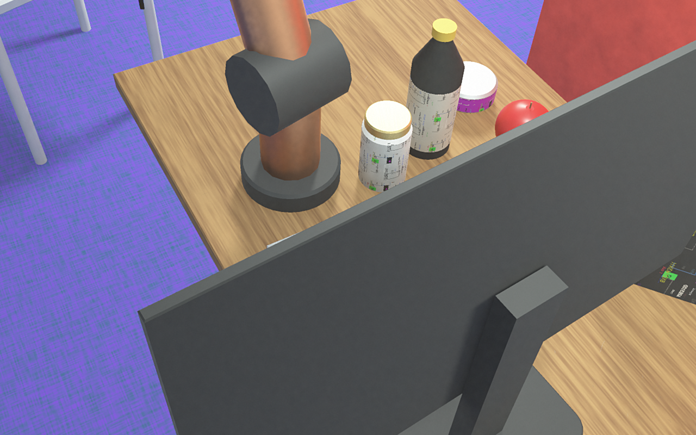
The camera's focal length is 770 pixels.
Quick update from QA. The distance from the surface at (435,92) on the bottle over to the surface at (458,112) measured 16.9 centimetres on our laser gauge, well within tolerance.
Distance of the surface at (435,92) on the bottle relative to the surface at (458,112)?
16.9 centimetres
